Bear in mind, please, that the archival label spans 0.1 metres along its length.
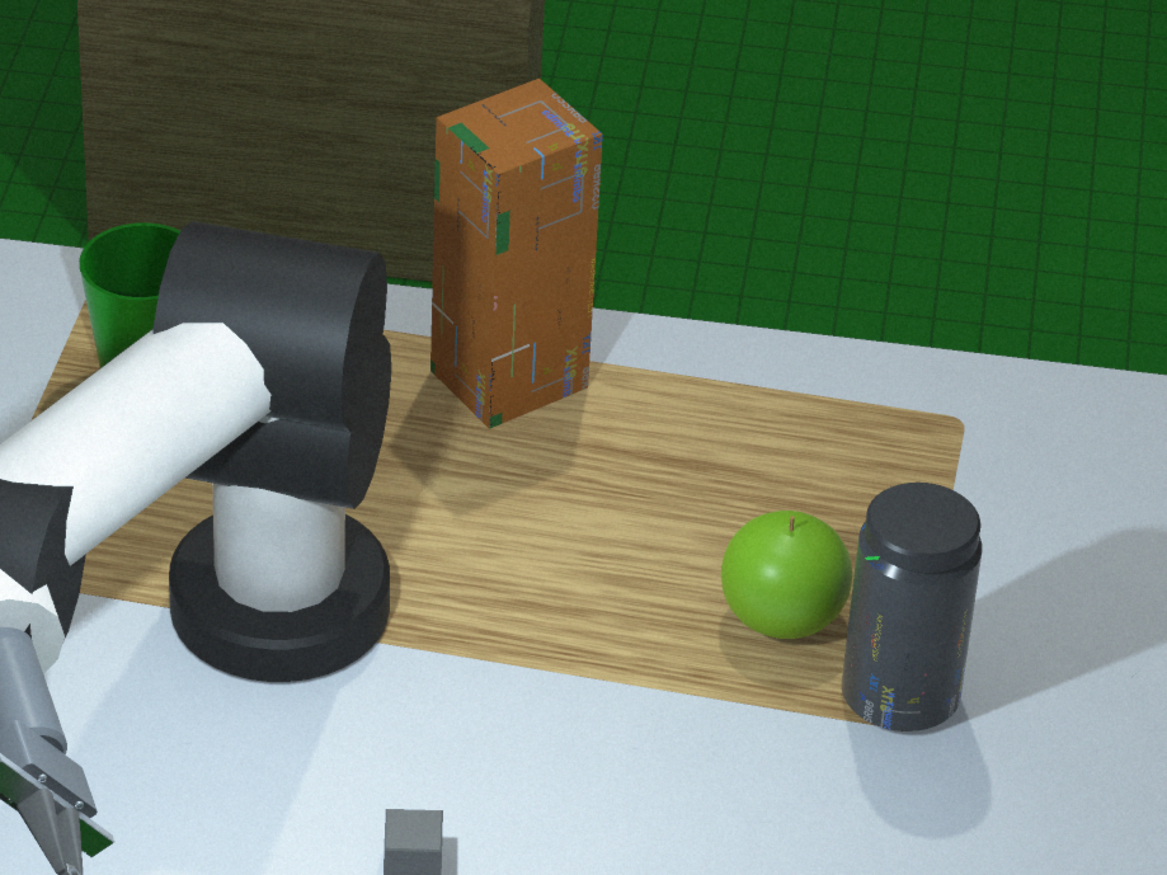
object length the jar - 0.15 metres
